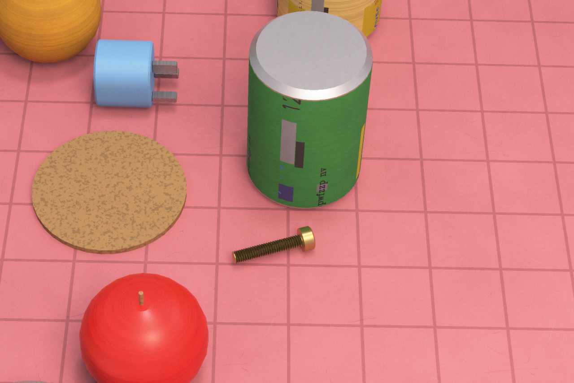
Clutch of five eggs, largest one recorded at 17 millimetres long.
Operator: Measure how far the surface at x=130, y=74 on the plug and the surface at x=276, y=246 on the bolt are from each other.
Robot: 154 millimetres
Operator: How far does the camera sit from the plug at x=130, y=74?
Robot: 941 millimetres
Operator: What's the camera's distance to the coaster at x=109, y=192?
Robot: 920 millimetres
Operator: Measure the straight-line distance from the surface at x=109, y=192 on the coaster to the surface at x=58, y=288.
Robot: 77 millimetres
